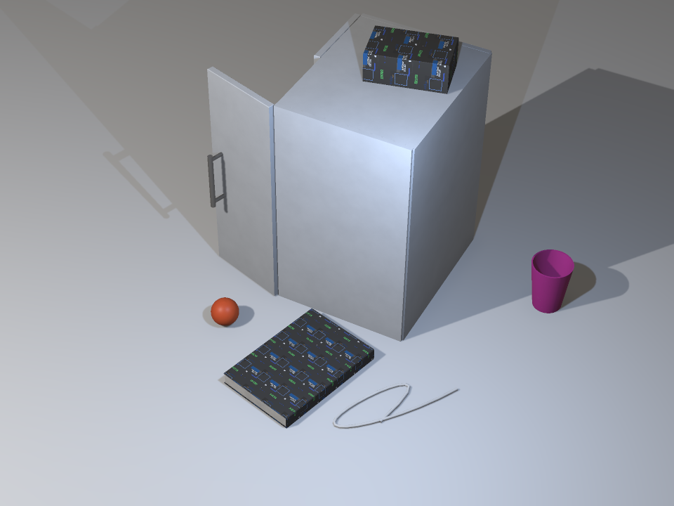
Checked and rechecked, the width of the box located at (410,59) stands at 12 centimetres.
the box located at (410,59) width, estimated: 12 centimetres
